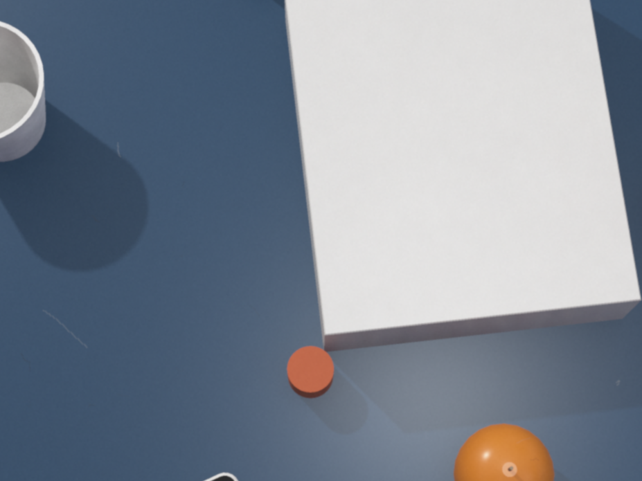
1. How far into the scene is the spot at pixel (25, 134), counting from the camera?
104.4 cm
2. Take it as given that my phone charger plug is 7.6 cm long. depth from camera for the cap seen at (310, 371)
102.8 cm
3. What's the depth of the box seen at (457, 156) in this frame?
102.8 cm
